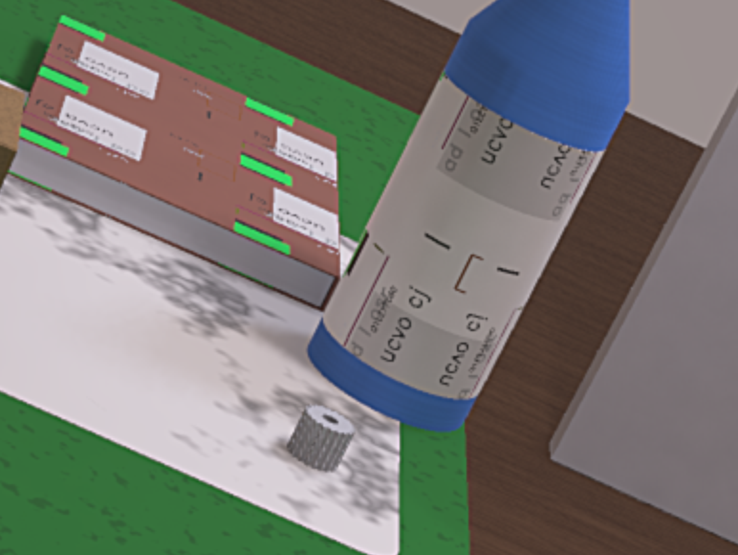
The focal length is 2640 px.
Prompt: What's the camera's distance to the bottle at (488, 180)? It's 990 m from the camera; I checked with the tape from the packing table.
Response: Roughly 989mm. The 990 m figure must have the wrong number or unit.

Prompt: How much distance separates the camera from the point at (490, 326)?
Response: about 1015mm

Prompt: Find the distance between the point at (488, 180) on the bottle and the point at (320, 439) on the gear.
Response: about 125mm

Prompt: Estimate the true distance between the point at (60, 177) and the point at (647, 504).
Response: about 2404mm

